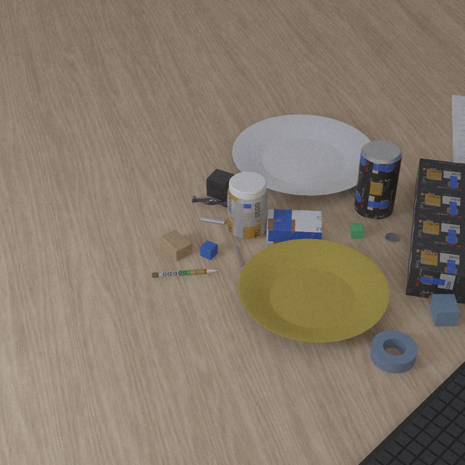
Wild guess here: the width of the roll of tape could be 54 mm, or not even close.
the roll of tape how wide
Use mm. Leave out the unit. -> 62
